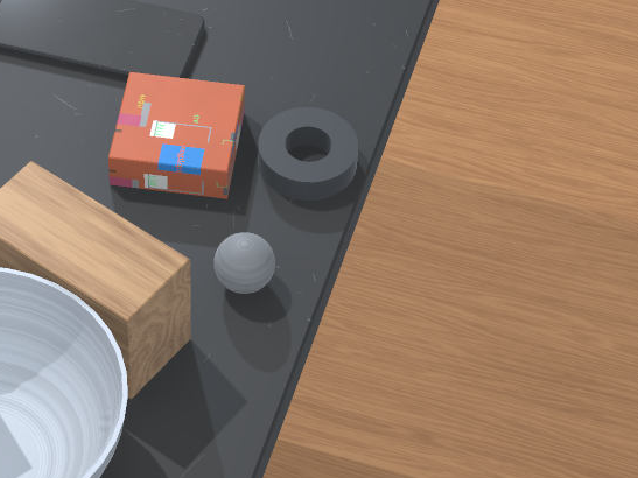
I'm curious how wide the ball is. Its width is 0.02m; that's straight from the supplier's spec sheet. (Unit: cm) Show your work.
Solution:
Real span ≈ 2.0 cm (from the question)
There's nothing to calculate: the width is 2.0 cm.
